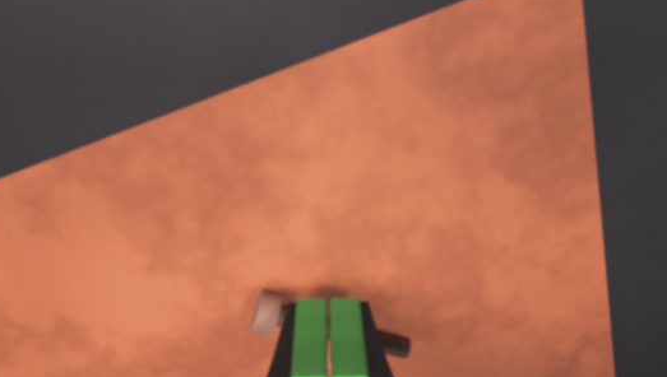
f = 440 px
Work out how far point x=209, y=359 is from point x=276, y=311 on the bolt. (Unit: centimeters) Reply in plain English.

approx 3.6 centimeters

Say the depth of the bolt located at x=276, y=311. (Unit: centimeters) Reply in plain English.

It's about 10.9 centimeters away.

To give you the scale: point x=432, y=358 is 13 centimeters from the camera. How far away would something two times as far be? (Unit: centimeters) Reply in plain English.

That comes to 26 centimeters.

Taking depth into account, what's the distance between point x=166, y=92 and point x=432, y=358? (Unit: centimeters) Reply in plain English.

10.2 centimeters

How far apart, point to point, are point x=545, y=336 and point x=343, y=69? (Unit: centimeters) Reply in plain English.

Straight line: 9.6 centimeters.

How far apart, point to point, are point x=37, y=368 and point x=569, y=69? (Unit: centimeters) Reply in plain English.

16 centimeters

